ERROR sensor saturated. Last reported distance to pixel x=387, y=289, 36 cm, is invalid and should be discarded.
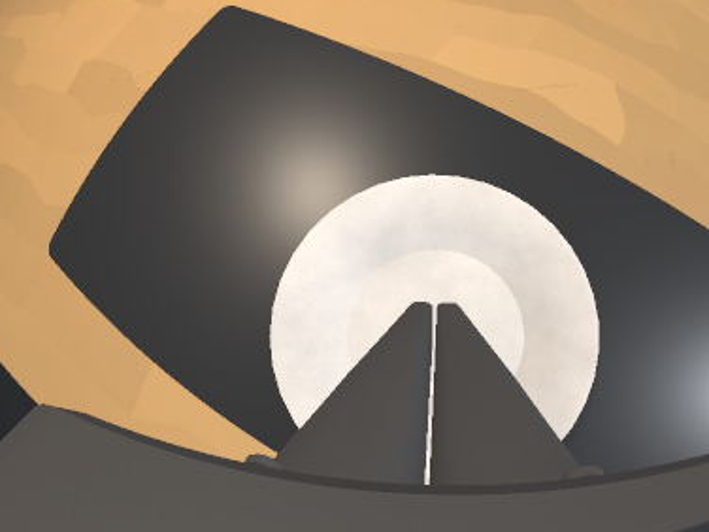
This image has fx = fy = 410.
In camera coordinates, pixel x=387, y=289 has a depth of 19.4 cm.
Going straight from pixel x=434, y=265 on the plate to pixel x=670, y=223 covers 14.4 cm.
